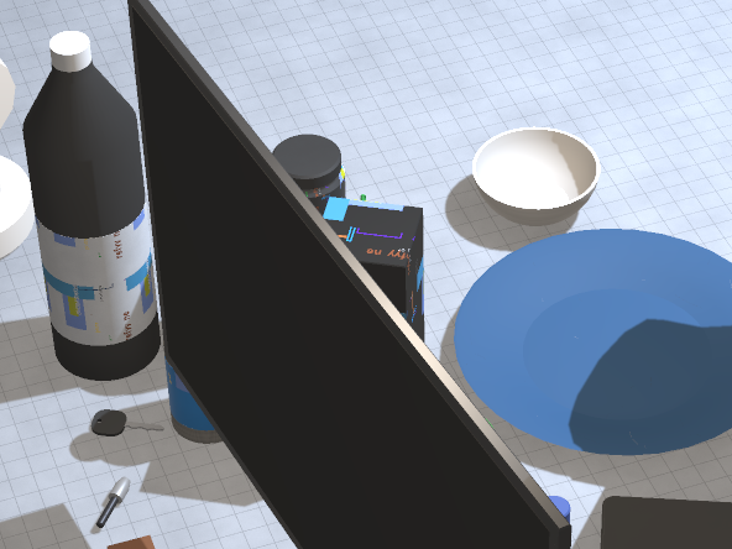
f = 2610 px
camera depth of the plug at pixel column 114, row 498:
2.01 m
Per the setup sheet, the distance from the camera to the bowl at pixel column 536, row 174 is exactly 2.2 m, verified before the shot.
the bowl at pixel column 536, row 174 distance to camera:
2.2 m
